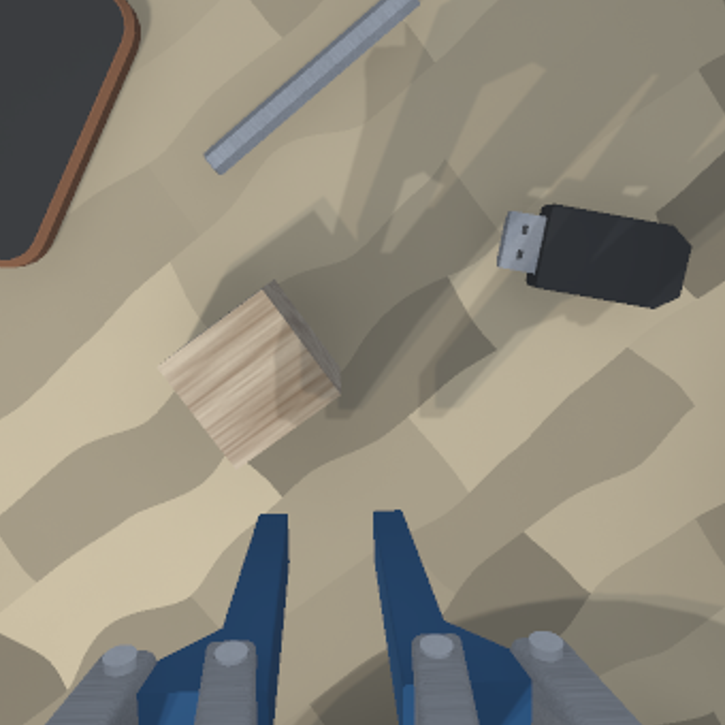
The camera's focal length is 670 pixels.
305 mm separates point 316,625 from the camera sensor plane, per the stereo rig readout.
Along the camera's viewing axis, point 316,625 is 305 mm out.
